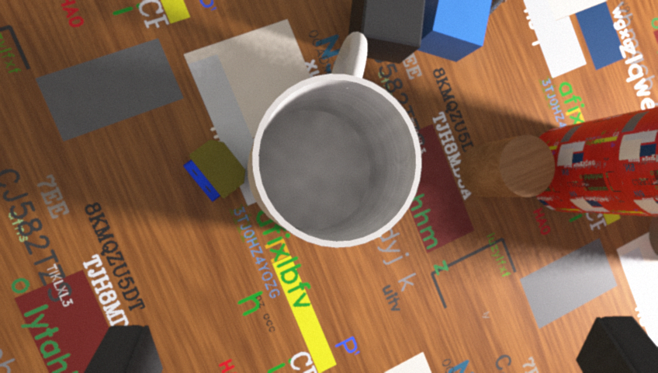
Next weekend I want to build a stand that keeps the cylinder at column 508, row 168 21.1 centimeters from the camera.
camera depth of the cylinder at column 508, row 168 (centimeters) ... 28.7
